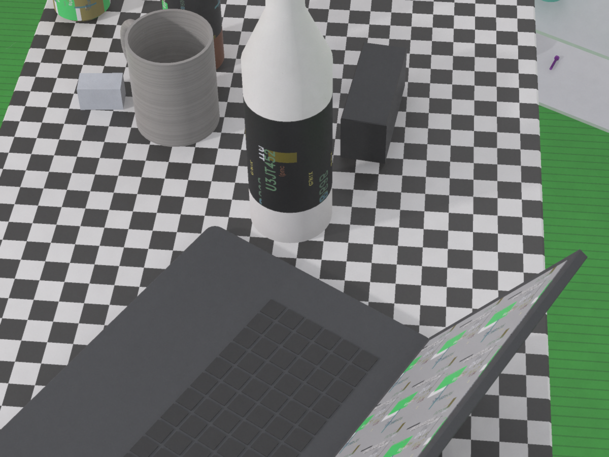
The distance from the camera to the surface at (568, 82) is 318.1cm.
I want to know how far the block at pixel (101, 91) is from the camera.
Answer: The camera is 164.4cm from the block at pixel (101, 91).
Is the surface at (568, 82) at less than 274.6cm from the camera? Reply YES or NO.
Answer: NO
